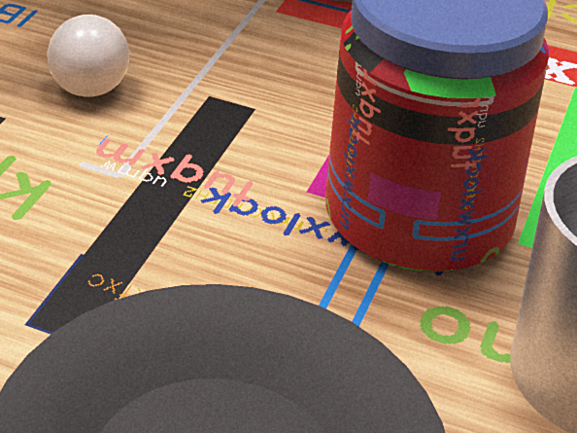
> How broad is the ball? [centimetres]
about 3.8 centimetres
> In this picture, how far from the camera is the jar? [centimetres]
about 49 centimetres
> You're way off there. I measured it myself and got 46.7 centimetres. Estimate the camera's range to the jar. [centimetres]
46.7 centimetres
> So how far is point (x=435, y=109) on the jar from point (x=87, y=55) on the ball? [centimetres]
about 18 centimetres
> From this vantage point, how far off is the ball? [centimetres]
about 58.5 centimetres
